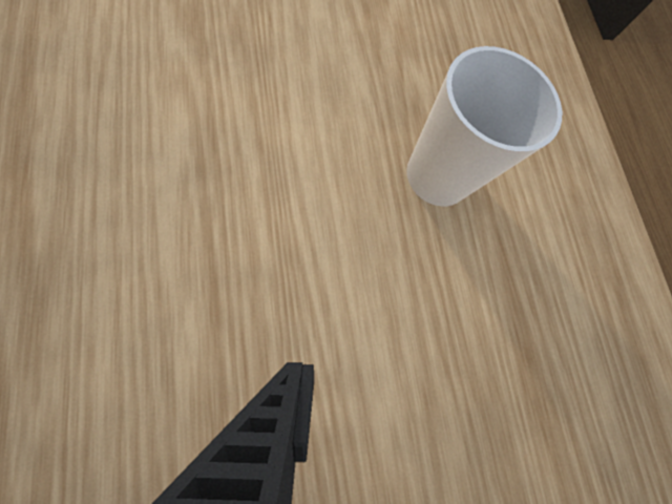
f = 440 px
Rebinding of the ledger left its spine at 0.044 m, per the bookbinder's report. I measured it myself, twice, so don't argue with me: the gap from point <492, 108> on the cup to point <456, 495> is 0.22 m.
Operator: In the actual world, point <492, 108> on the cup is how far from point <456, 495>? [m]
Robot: 0.22 m
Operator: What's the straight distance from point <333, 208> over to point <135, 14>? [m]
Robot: 0.188 m
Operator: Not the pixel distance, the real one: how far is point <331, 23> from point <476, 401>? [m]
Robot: 0.28 m
